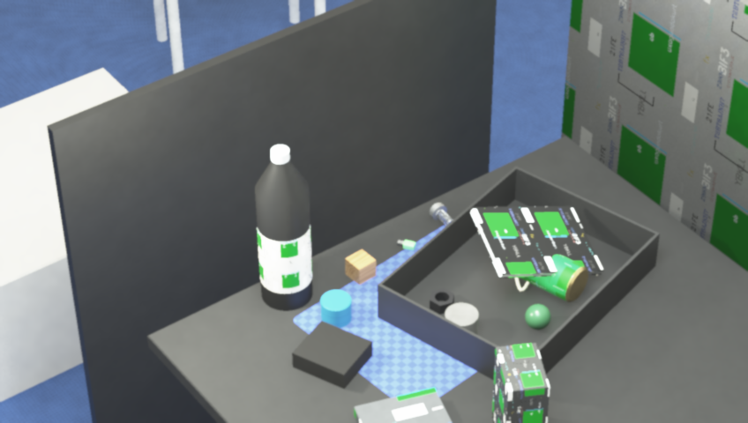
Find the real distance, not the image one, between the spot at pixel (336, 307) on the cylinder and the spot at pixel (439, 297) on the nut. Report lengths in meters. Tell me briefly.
Close to 0.19 m.
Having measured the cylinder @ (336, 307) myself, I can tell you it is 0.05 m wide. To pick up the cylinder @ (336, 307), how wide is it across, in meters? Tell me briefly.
The answer is 0.05 m.
